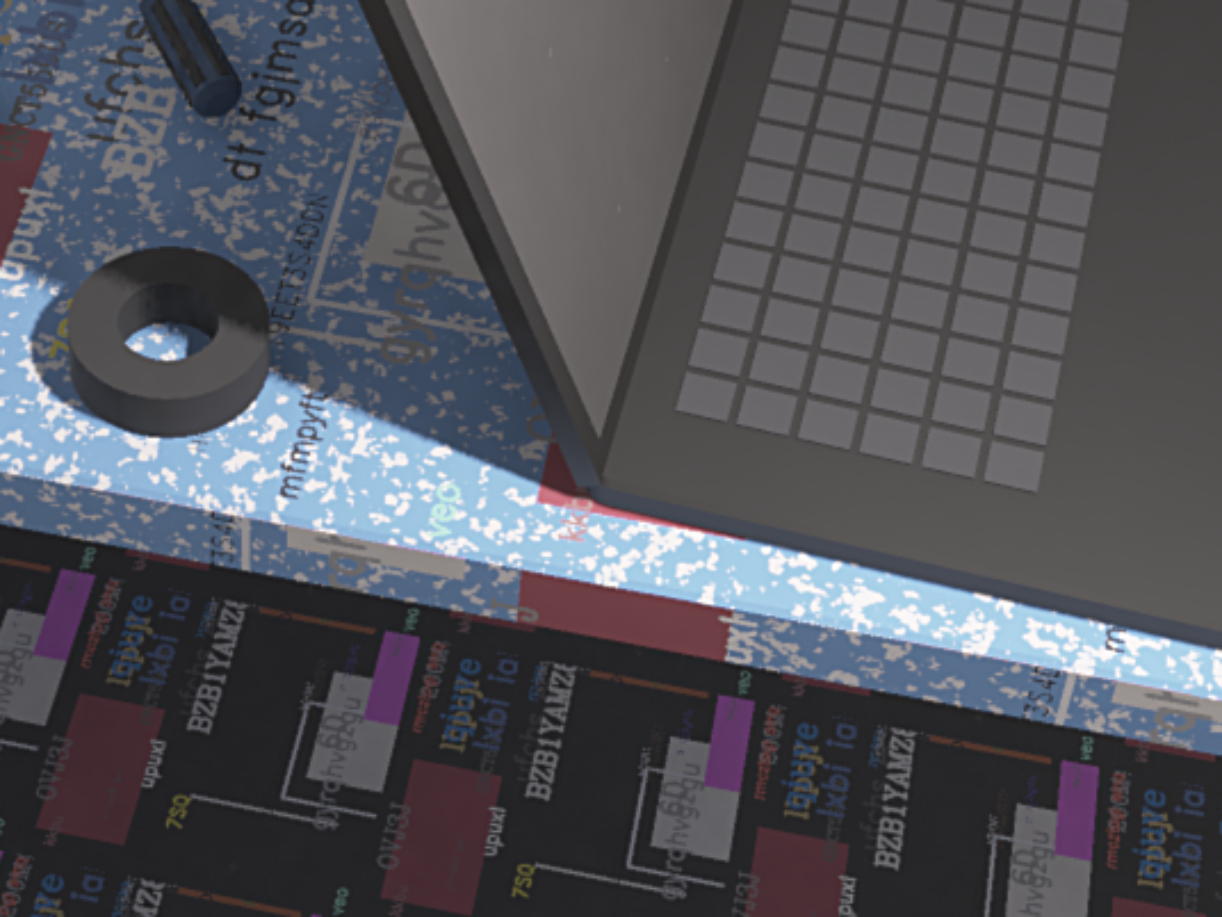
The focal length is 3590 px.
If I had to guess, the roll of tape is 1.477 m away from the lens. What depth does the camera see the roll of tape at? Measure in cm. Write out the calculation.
Physical span ≈ 6.1 cm
Endpoints: (69, 342), (267, 342)
Span in pixels = 267 - 69 = 198 px
Distance = focal length · physical span / span in pixels = 3590 · 6.1 / 198 = 110.6 cm
